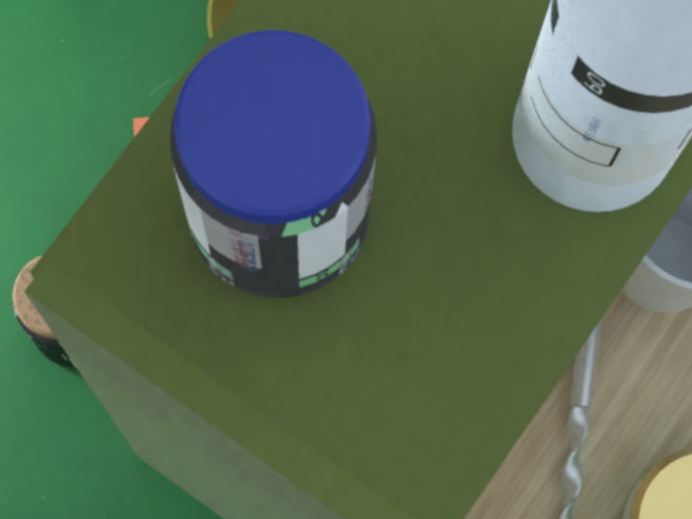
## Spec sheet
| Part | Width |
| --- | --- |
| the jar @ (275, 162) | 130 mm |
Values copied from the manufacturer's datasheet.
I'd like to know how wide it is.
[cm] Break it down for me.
Real size = 13.0 cm (as stated)
So the width is 13.0 cm.
